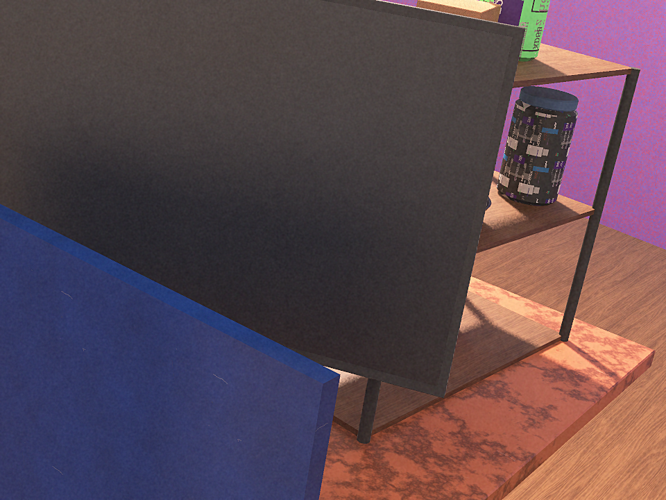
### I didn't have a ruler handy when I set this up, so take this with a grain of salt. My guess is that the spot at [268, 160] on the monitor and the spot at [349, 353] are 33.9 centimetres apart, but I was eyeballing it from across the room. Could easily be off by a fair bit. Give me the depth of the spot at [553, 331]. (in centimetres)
147 centimetres.

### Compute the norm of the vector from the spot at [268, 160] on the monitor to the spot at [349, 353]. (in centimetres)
21.5 centimetres.

